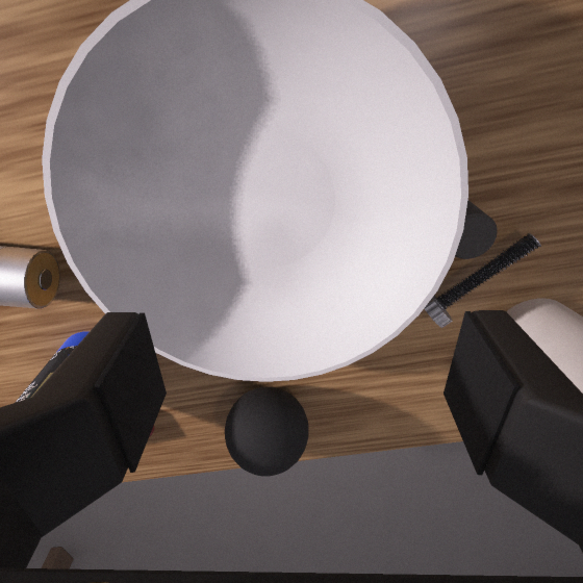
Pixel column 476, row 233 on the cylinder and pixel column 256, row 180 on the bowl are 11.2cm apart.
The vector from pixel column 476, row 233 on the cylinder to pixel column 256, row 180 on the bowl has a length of 11.2cm.
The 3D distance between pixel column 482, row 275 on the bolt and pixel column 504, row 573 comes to 241.2cm.
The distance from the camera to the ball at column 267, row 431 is 23.1cm.
